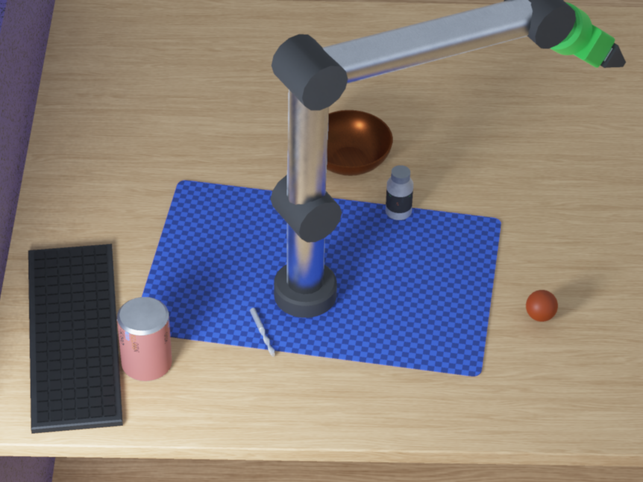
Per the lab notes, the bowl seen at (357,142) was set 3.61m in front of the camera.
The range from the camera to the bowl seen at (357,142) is 3.61m.
